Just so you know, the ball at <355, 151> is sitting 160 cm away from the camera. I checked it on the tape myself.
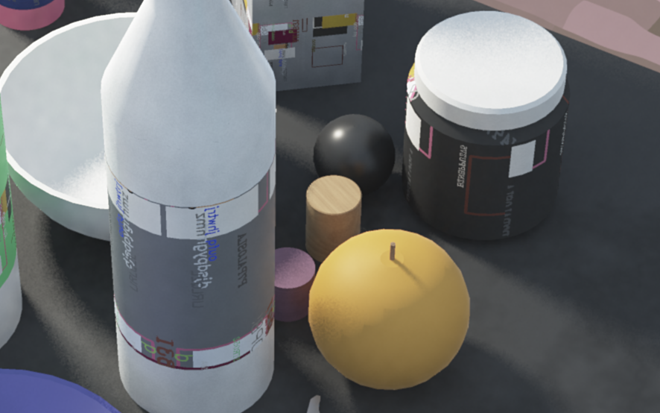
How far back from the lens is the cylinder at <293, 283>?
The distance from the camera to the cylinder at <293, 283> is 154 cm.
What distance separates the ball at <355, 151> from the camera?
The range from the camera to the ball at <355, 151> is 160 cm.
